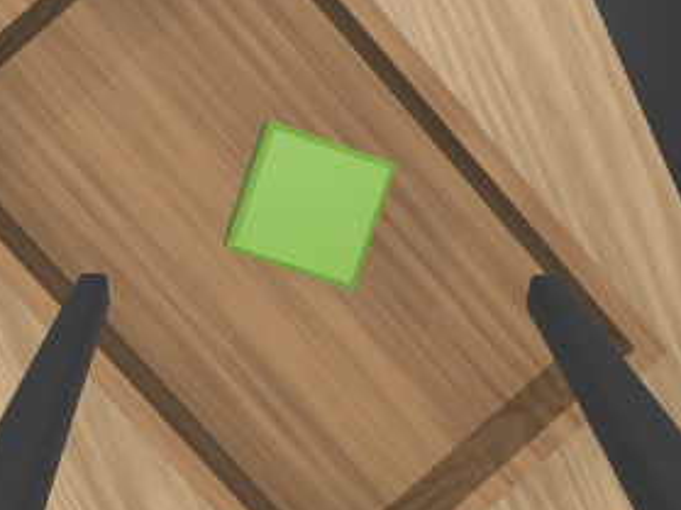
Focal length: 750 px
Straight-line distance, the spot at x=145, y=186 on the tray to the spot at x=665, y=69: 126 mm.
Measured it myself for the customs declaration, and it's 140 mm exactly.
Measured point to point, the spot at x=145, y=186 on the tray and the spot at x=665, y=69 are 140 mm apart.
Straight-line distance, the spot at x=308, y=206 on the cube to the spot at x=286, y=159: 11 mm.
